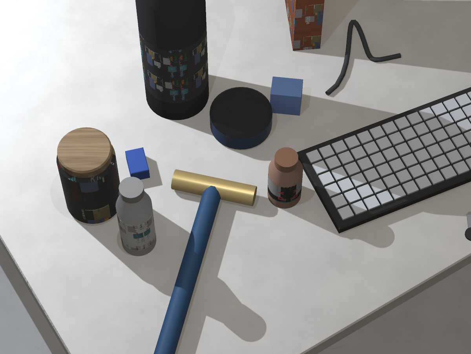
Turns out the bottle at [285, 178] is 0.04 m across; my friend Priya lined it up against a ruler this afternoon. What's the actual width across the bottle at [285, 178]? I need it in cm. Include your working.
True size = 4.0 cm (given)
So the width is 4.0 cm.
